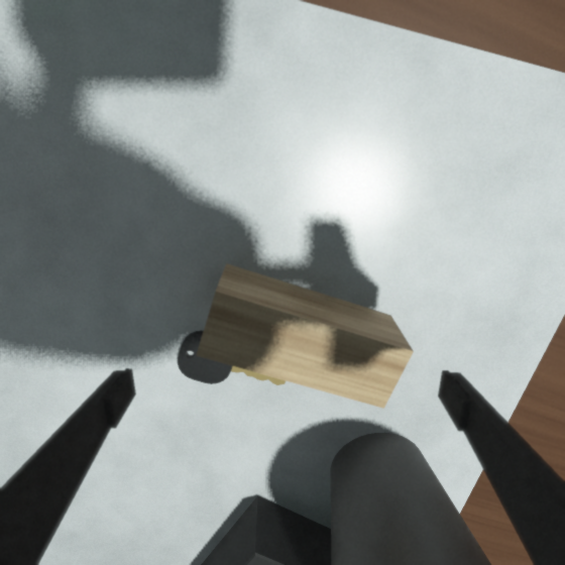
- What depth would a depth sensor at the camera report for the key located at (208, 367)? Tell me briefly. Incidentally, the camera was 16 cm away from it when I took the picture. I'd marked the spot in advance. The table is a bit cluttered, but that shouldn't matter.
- 16 cm.
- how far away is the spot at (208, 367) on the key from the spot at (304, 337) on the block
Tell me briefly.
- It comes to 5.2 cm.
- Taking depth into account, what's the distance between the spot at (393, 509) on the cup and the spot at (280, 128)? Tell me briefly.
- 13.5 cm
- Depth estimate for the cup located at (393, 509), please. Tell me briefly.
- 13.6 cm from the camera.
